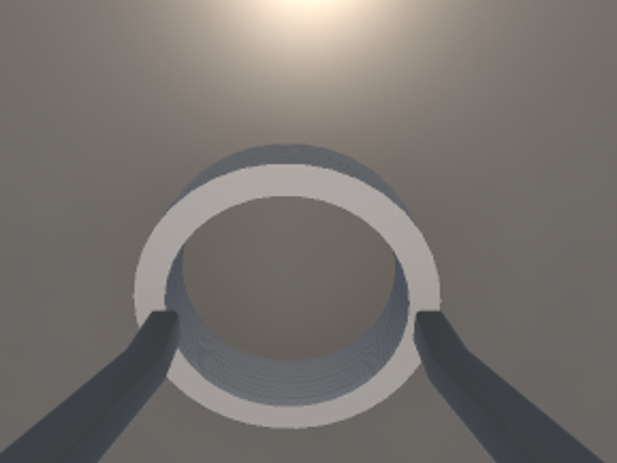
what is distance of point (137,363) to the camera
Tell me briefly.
Somewhere near 0.123 meters.
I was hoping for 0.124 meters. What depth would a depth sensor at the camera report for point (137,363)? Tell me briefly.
Its depth is about 0.123 meters.
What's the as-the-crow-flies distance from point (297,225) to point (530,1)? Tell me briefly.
Estimated: 0.098 meters.
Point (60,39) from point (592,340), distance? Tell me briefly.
That's roughly 0.211 meters.
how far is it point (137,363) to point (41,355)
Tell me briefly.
It comes to 0.09 meters.
